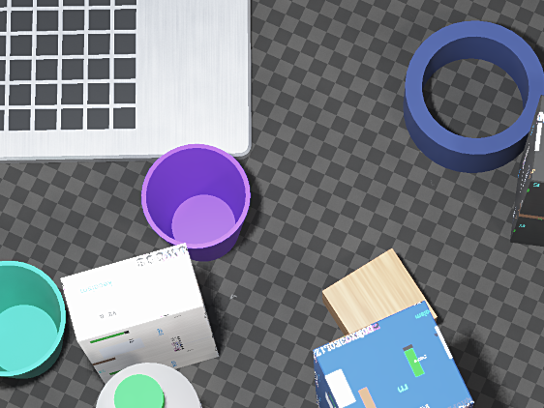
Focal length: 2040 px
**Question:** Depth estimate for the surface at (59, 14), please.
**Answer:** 1.5 m.

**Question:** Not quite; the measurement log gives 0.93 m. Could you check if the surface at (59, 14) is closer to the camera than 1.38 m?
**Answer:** Yes.

